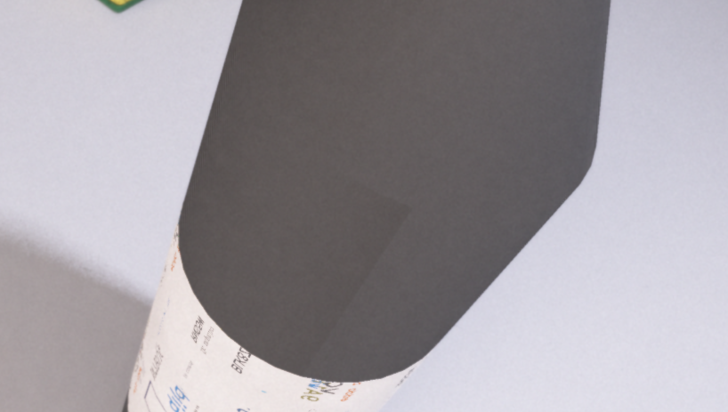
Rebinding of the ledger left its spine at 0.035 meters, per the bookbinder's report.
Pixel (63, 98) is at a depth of 0.437 meters.
